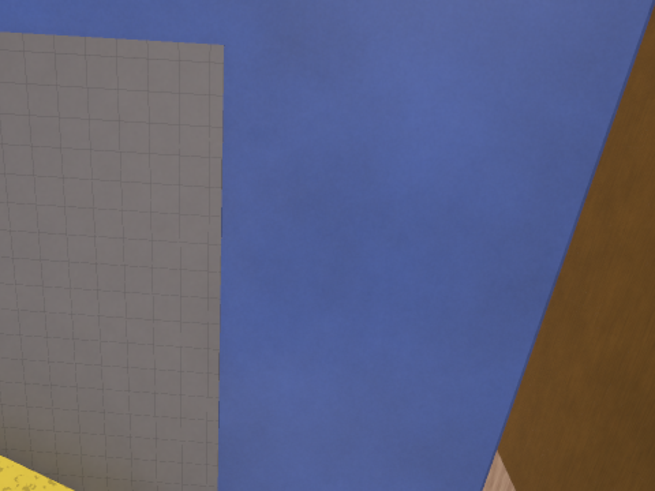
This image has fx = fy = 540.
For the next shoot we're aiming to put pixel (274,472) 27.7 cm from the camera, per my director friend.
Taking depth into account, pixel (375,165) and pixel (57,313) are 12.4 cm apart.
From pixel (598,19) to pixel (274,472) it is 19.1 cm.
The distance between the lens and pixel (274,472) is 20.8 cm.
